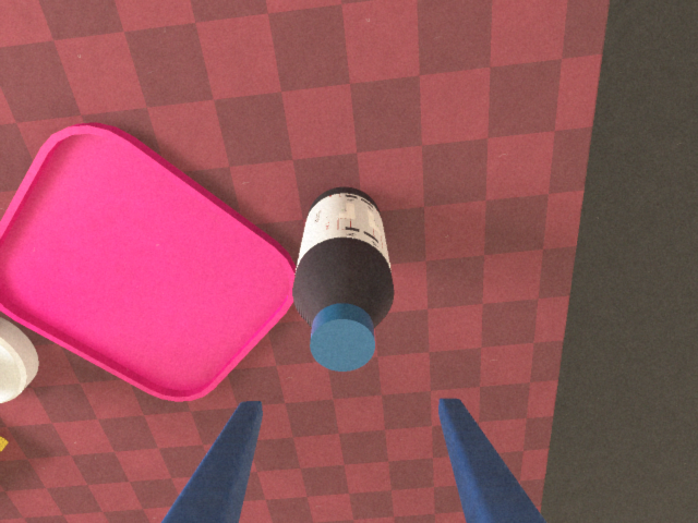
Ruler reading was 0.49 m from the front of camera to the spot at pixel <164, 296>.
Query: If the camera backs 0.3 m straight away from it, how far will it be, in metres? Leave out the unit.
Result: 0.79
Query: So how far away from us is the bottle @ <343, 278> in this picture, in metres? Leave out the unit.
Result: 0.3
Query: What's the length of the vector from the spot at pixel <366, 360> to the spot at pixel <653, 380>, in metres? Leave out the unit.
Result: 2.027
